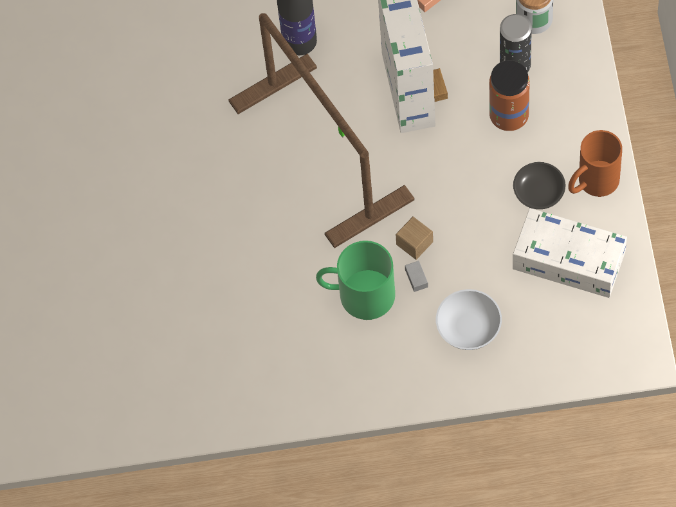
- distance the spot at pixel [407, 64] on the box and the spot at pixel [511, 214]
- Taking depth into account, the spot at pixel [407, 64] on the box and the spot at pixel [511, 214] are 0.32 metres apart.
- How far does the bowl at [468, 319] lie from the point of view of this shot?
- The distance between the lens and the bowl at [468, 319] is 4.77 metres.
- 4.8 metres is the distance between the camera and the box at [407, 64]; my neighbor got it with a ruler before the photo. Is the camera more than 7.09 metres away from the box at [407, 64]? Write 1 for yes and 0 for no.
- 0
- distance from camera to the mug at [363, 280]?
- The camera is separated from the mug at [363, 280] by 4.87 metres.
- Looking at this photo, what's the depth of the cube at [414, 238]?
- Seen from the camera, the cube at [414, 238] lies at a depth of 4.86 metres.
